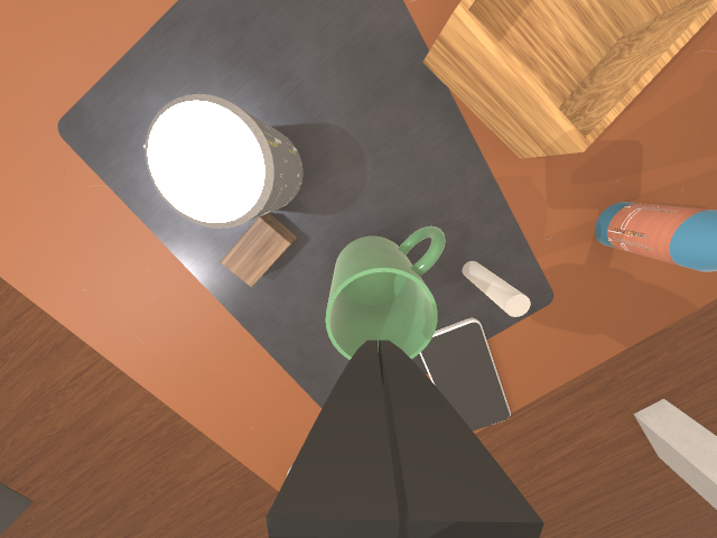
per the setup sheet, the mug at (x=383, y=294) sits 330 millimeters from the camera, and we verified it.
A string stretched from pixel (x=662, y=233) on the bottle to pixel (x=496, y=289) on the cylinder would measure 153 millimeters.
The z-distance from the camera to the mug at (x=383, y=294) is 330 millimeters.
